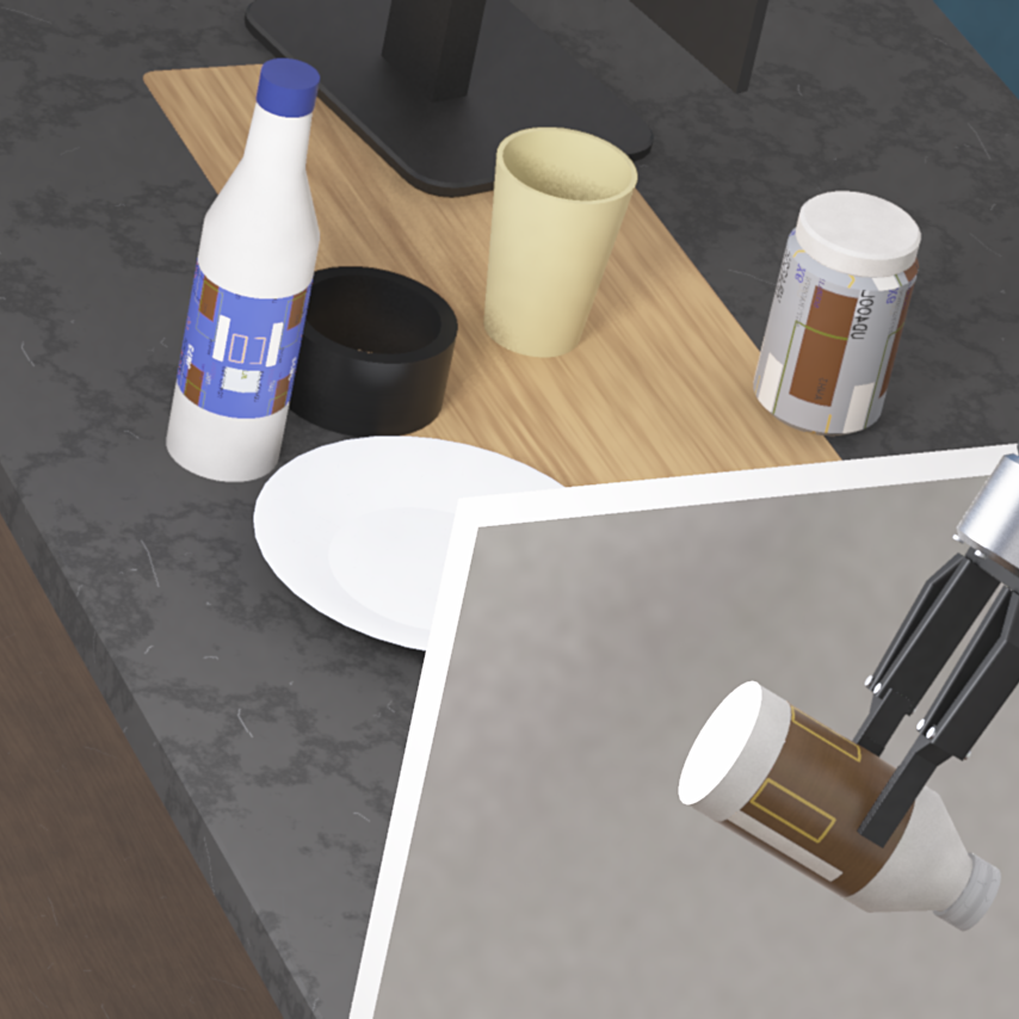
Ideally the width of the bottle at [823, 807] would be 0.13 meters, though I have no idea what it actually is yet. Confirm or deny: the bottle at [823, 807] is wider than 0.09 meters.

no

